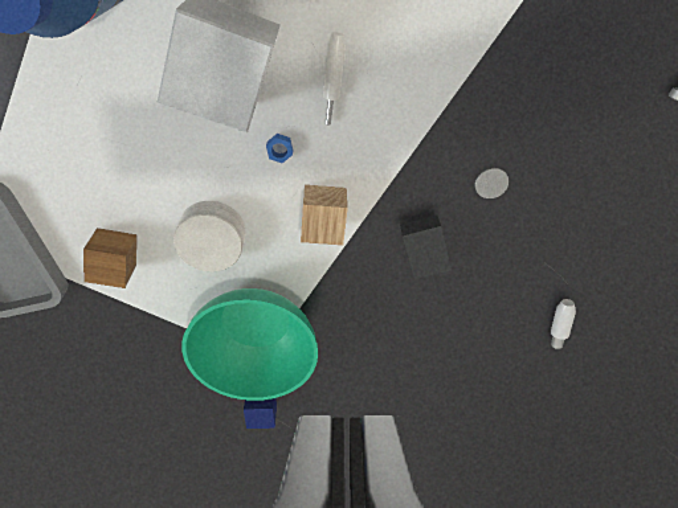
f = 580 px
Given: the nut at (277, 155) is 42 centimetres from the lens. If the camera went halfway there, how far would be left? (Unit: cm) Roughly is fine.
21 centimetres
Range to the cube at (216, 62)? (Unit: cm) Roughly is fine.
approximately 33 centimetres
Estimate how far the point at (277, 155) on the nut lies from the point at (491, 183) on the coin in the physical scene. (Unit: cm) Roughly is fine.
approximately 16 centimetres
